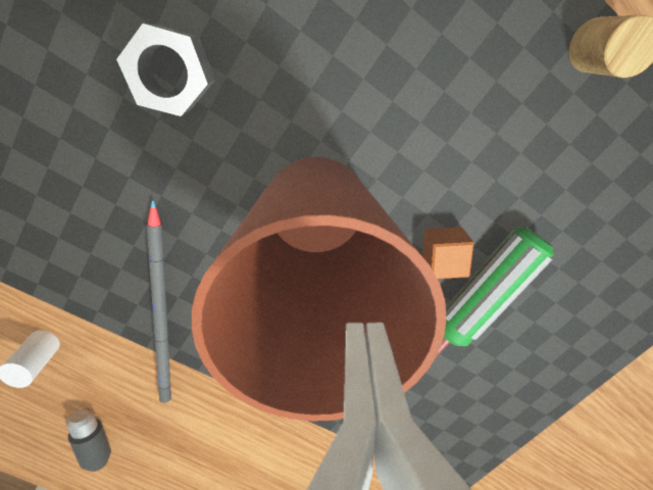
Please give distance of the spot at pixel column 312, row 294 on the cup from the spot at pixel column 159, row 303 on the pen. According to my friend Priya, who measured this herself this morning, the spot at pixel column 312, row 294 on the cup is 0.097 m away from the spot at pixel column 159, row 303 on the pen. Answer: 0.097 m
